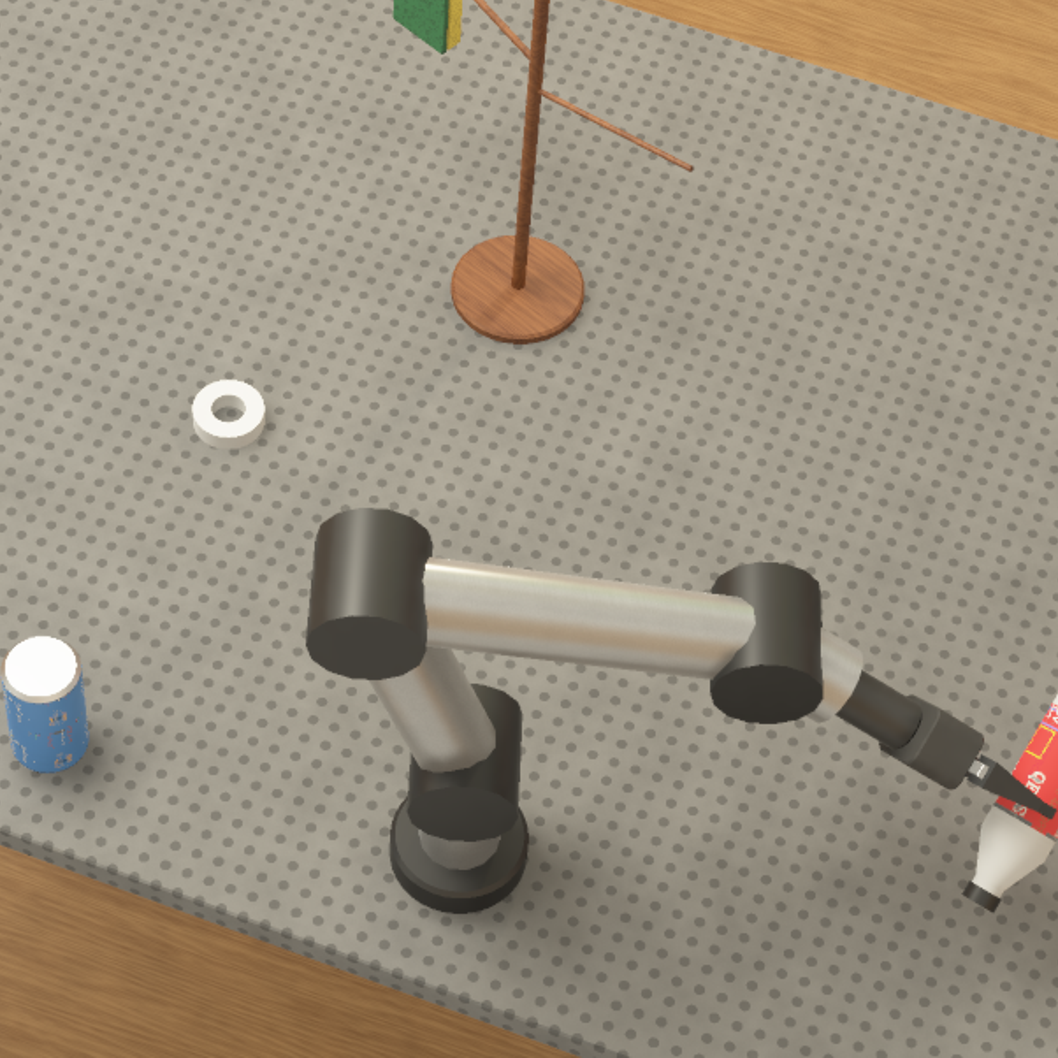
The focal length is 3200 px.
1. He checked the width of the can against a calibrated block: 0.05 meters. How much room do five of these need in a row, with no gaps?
That would be 0.25 meters.
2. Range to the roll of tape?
The depth is 2.29 meters.
